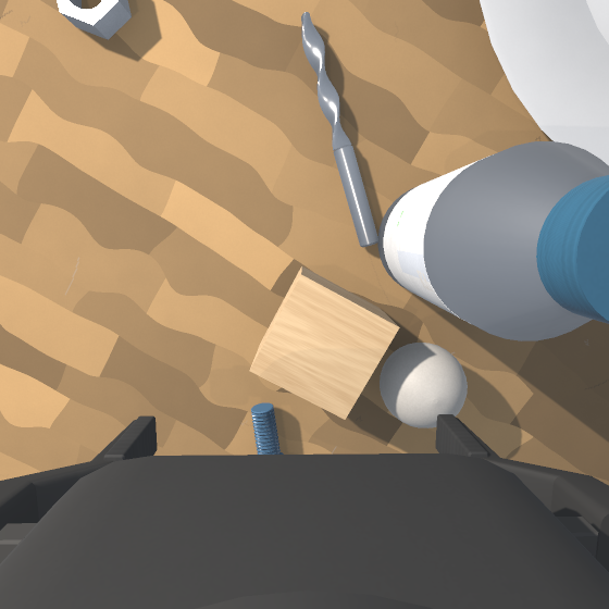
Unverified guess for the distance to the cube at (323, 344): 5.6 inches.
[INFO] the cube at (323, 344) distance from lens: 6.6 inches
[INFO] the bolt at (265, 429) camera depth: 8.1 inches
